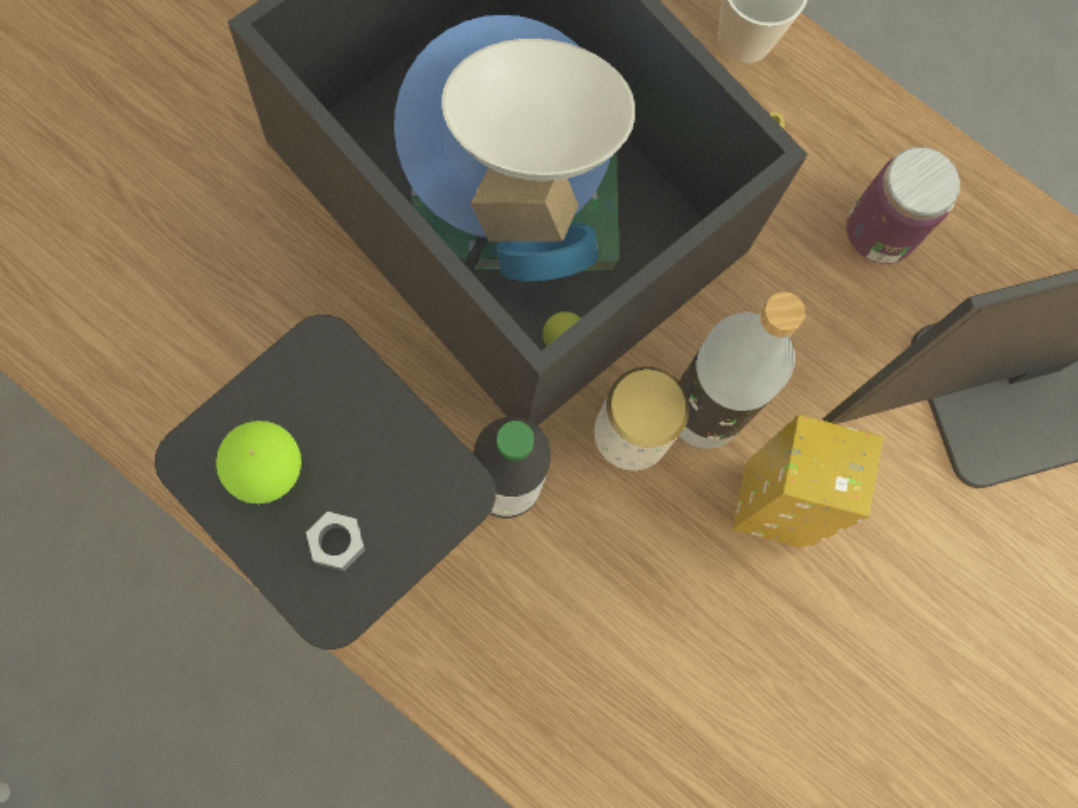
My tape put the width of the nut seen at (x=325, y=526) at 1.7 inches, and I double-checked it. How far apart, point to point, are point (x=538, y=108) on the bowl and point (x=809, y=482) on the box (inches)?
A string stretched from point (x=538, y=108) on the bowl to point (x=809, y=482) on the box would measure 16.6 inches.

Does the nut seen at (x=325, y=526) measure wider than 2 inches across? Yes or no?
No.

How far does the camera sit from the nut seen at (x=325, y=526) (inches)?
Along the camera's viewing axis, the nut seen at (x=325, y=526) is 37.5 inches out.

